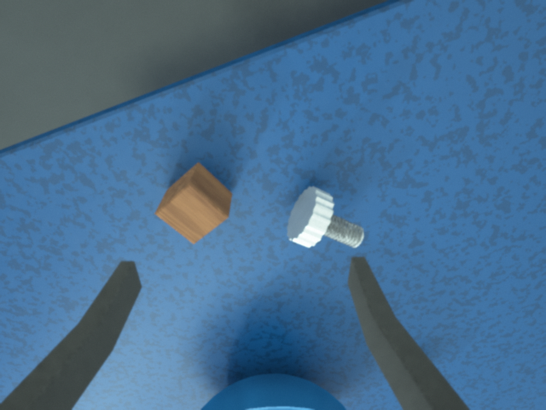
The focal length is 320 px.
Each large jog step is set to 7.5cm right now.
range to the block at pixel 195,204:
18.6cm.
